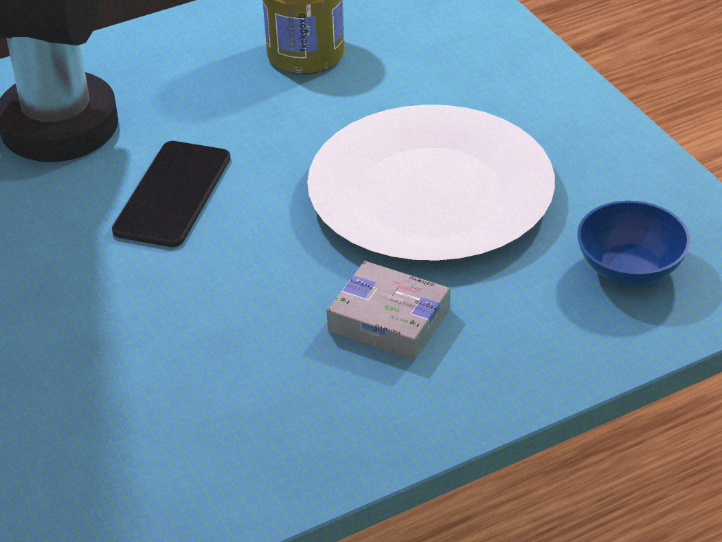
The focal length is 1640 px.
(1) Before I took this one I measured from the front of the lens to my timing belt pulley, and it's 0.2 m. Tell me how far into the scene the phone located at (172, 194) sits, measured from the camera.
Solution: Approx. 1.65 m
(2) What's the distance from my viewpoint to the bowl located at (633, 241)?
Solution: Approx. 1.58 m
